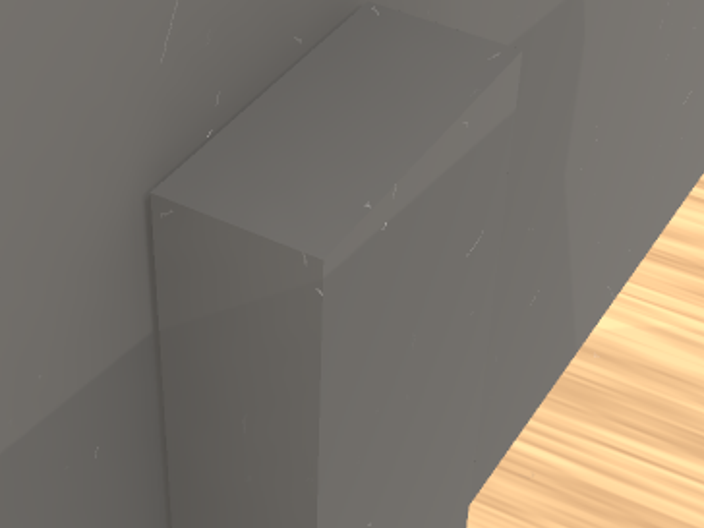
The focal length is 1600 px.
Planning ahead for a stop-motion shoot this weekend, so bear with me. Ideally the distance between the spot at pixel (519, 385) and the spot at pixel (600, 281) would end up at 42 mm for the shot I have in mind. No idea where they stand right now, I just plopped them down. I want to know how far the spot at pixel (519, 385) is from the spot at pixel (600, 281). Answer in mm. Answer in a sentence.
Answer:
A straight line from the spot at pixel (519, 385) to the spot at pixel (600, 281) would be 52 mm long.
